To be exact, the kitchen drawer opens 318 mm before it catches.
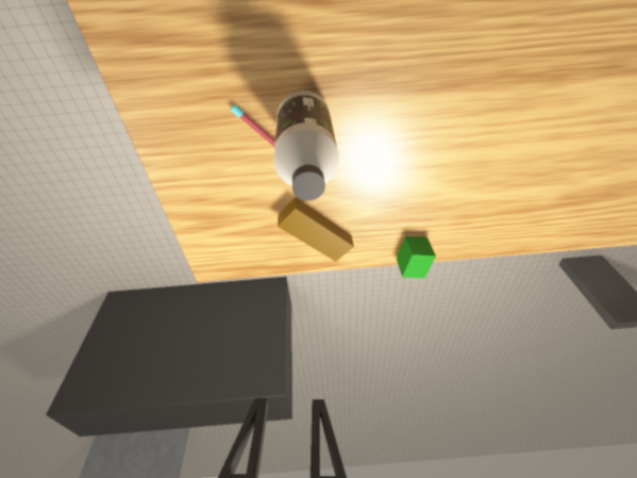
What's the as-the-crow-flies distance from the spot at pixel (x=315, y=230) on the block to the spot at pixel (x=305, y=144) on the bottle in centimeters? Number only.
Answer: 20.1
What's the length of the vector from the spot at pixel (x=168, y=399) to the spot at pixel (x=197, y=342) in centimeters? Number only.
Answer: 24.1
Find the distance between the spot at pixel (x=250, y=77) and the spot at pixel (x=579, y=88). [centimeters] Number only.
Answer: 39
